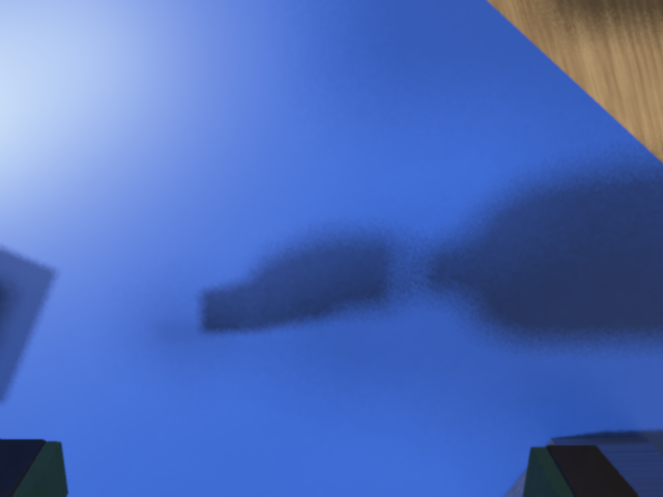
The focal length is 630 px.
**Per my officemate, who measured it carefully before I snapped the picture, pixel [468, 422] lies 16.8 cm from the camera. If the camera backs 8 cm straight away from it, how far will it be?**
It works out to 24.8 cm.

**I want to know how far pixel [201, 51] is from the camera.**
13.2 cm from the camera.

